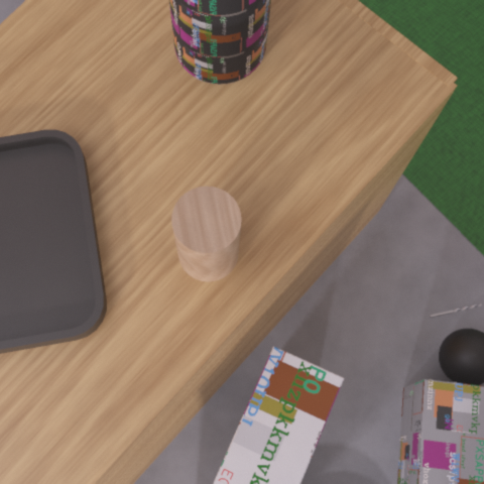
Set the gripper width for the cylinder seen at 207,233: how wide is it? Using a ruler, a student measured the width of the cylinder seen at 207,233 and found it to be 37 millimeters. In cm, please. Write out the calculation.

Real size = 3.7 cm (given)
No estimate is needed, so the answer is 3.7 cm.
